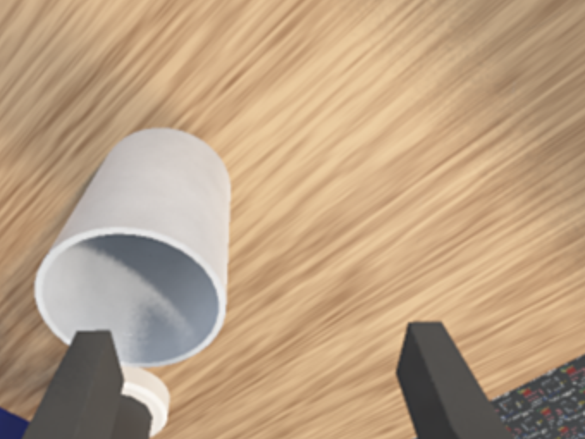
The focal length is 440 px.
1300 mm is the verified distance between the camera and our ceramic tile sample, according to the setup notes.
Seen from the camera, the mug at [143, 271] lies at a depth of 274 mm.
